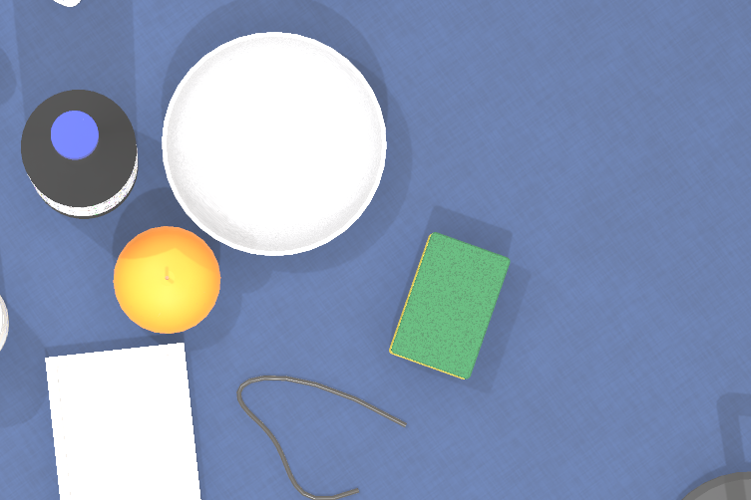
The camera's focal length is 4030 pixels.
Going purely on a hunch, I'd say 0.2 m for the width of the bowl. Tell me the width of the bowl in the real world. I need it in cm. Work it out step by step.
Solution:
Depth: about 280.4 cm
Endpoints: (194, 65), (352, 222)
Size in the image = sqrt((352 - 194)^2 + (222 - 65)^2) = 223 px
True size = depth * size in the image / focal length = 280.4 * 223 / 4030 = 15.5 cm
